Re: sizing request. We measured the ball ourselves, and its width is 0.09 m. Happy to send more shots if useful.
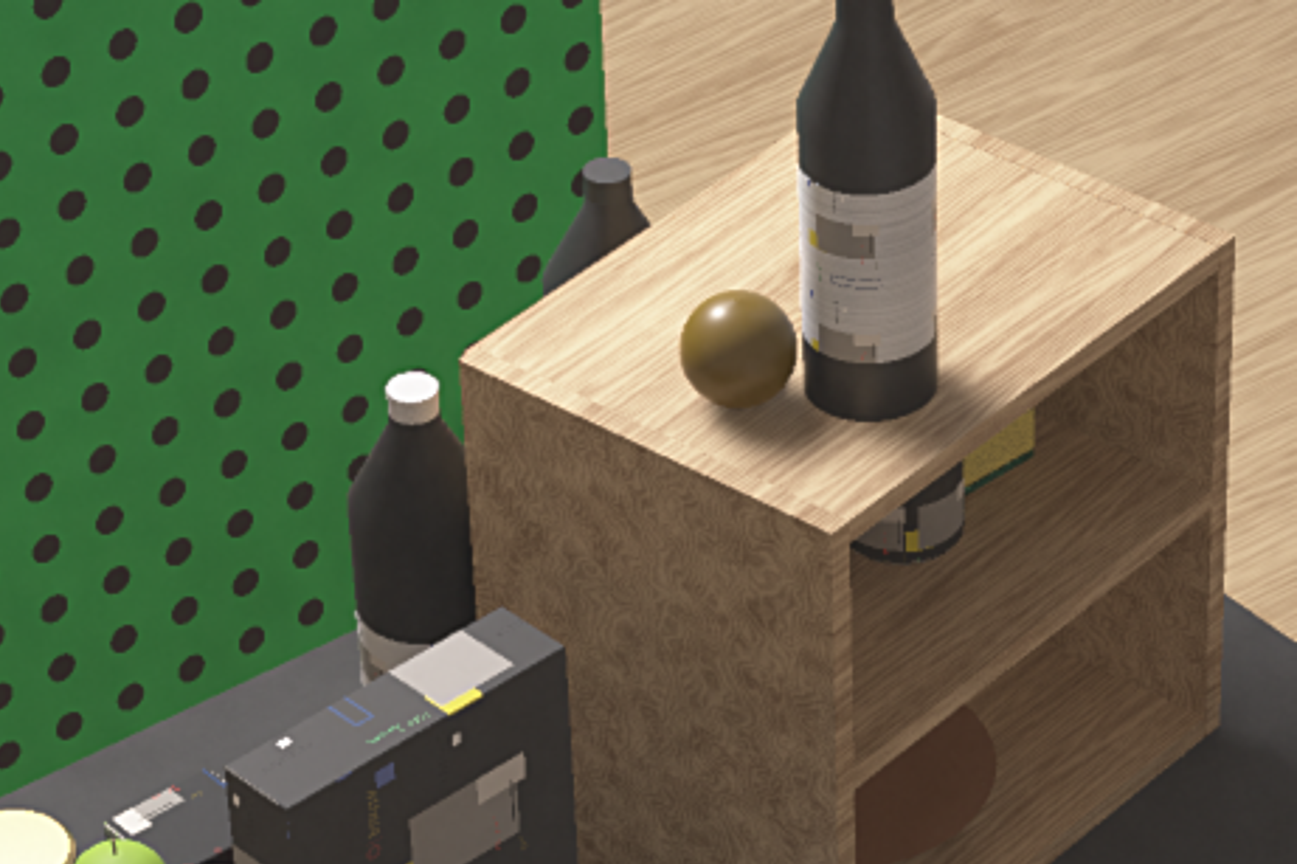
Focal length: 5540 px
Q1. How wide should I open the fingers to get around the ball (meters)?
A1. 0.09 m

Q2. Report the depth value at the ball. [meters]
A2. Around 4.21 m

